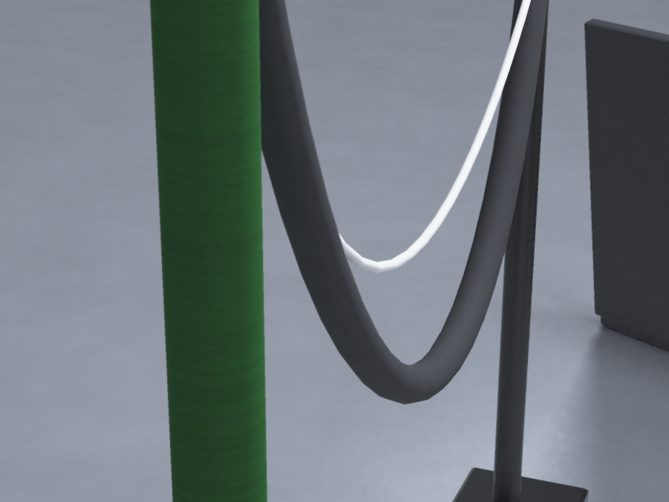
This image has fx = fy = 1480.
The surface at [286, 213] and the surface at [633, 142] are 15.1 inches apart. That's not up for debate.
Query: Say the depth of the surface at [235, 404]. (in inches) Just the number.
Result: 10.3
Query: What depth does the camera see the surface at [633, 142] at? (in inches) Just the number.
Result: 25.5
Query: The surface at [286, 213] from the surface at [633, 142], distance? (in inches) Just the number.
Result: 15.1
